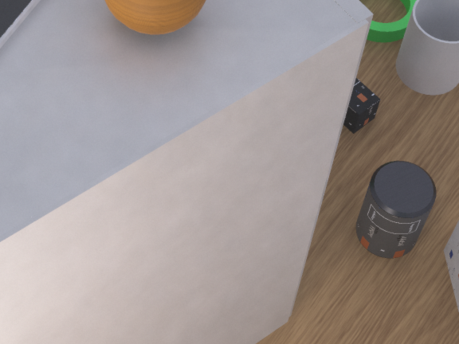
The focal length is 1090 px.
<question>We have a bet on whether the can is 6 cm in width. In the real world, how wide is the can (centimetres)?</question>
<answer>Around 7 cm across.</answer>
